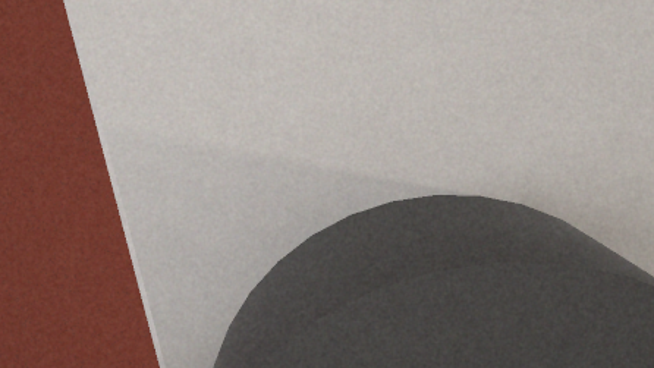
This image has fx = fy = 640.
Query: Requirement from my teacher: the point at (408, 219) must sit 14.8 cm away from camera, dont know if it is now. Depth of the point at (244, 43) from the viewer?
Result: Around 13.9 cm
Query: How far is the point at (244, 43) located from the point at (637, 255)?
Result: Around 10.2 cm
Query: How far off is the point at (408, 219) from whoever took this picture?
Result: Around 13.1 cm
